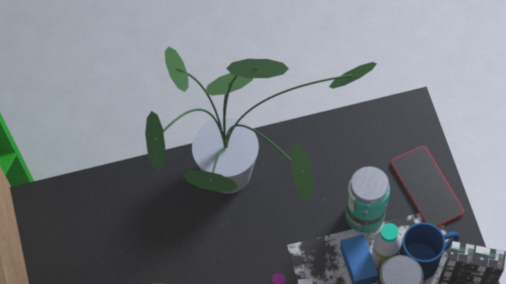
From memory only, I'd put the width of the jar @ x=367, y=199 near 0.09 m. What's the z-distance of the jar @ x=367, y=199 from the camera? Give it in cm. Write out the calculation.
True size ≈ 7.0 cm
Opposite edges: (347, 197), (387, 202)
Size in pixels = √((387 − 347)² + (202 − 197)²) = 40 px
Focal length ≈ 1100 px
Distance = focal length × true size / size in pixels = 1100 × 7.0 / 40 = 192.5 cm
